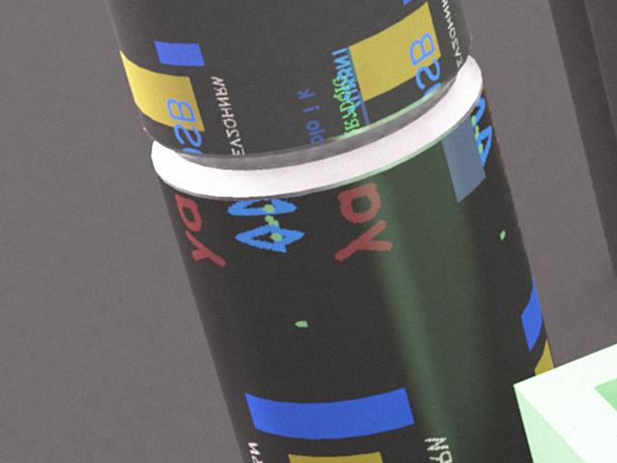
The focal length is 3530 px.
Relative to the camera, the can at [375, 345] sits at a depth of 75.2 centimetres.
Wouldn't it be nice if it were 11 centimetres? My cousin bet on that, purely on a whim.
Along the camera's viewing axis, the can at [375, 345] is 75.2 centimetres out.
